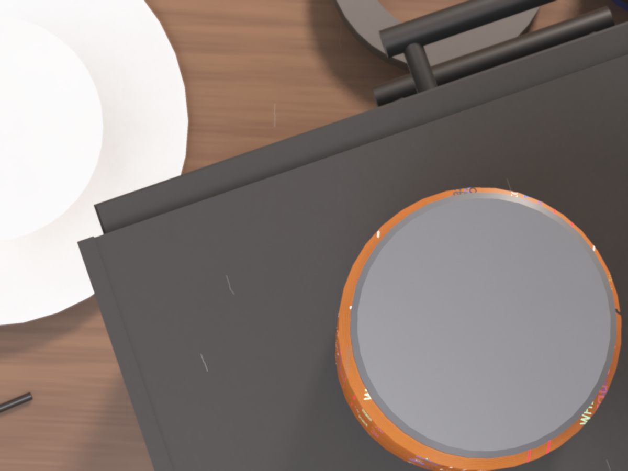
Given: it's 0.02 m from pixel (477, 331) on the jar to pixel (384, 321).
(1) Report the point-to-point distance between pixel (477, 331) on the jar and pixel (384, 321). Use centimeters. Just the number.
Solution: 2
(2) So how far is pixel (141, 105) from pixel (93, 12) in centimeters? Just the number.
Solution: 3.9
